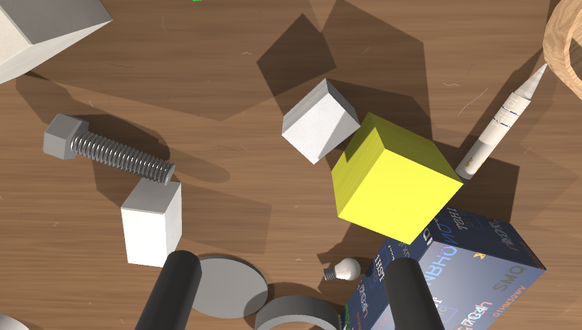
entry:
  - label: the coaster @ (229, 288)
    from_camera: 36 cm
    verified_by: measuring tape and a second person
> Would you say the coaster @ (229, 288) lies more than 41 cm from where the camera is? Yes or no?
No.
